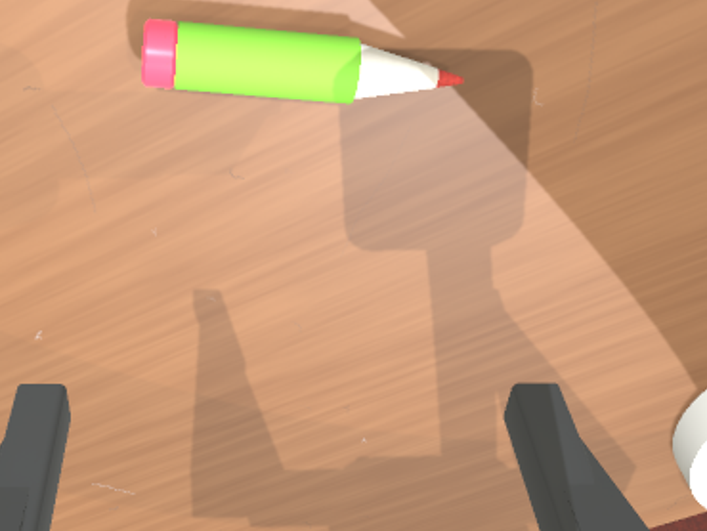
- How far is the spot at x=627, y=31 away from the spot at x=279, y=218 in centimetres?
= 11.4
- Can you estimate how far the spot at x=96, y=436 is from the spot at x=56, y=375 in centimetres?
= 3.7
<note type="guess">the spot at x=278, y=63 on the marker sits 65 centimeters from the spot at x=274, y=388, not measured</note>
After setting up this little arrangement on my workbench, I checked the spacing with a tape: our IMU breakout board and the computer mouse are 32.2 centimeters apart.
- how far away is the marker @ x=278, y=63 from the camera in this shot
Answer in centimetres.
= 22.7
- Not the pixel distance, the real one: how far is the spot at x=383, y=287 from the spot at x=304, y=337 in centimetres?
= 3.5
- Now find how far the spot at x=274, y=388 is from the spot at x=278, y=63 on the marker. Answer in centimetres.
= 14.3
